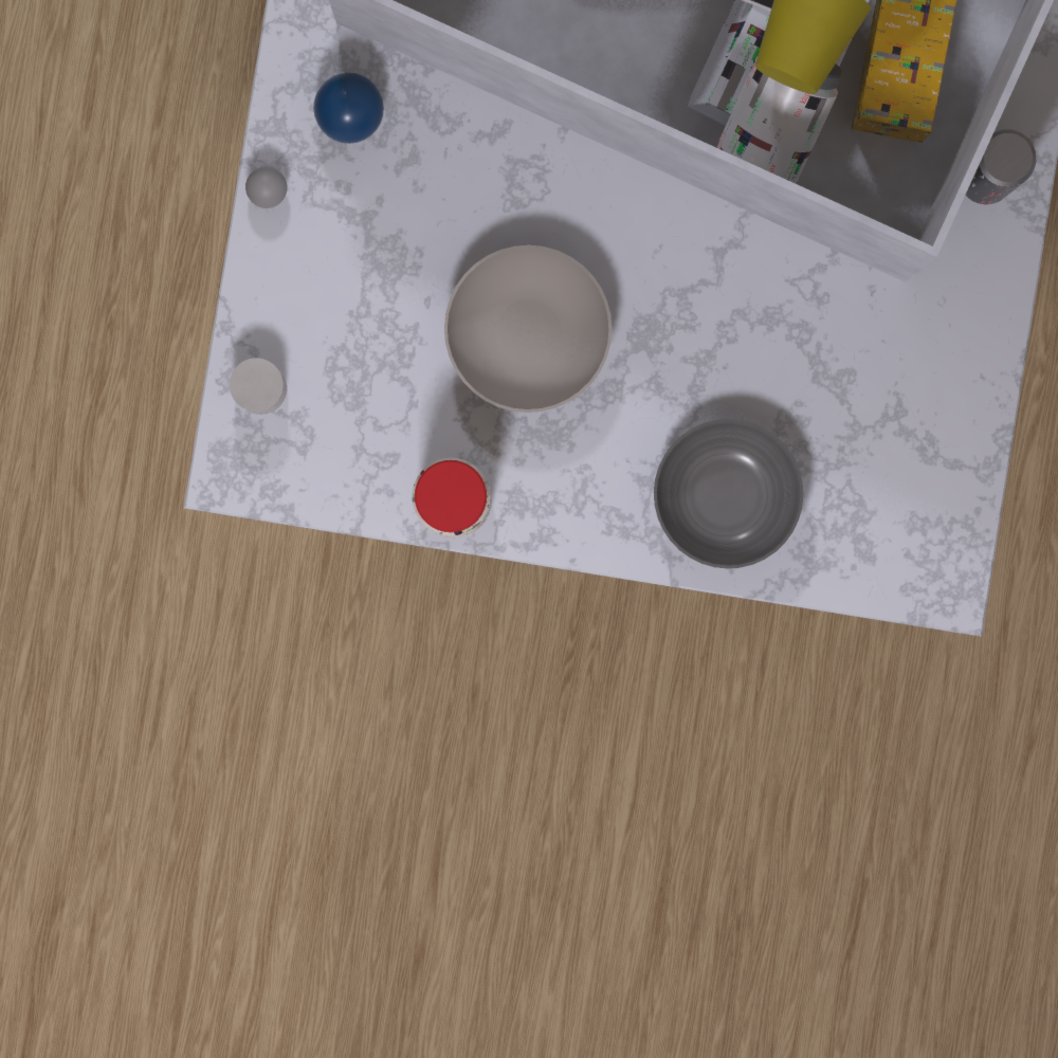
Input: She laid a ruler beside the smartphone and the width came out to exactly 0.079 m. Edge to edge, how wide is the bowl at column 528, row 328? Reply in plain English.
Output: The physical width of the bowl at column 528, row 328 comes out to 0.16 m.
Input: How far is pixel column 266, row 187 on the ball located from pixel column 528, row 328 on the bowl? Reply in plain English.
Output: Going straight from pixel column 266, row 187 on the ball to pixel column 528, row 328 on the bowl covers 0.28 m.
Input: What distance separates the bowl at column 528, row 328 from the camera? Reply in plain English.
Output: The bowl at column 528, row 328 has a depth from the camera of 2.83 m.
